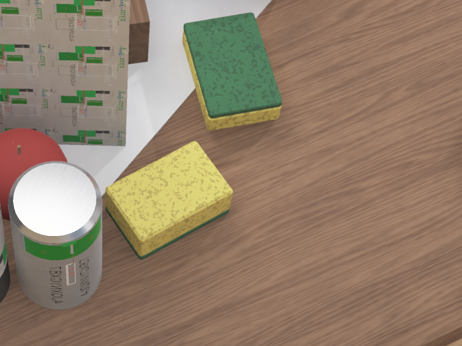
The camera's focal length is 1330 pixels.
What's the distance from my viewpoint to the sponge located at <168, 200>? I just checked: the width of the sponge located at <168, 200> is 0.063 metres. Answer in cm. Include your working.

Real span = 6.3 cm (from the question)
Endpoints: (149, 164), (188, 235)
Span in the image = sqrt((188 - 149)^2 + (235 - 164)^2) = 81 px
Distance from the camera = focal length * real span / span in the image = 1330 * 6.3 / 81 = 103.4 cm
